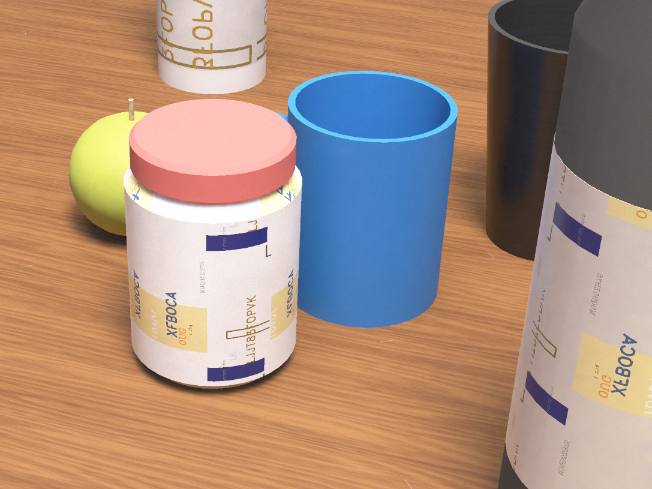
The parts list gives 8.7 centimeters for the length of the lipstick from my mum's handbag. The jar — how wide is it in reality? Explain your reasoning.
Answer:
Depth ~ 46.5 cm
Edges: (126, 243), (299, 243)
Size in the image = 299 - 126 = 173 px
Focal length ~ 1210 px
Physical size = depth * size in the image / focal length = 46.5 * 173 / 1210 = 6.6 cm
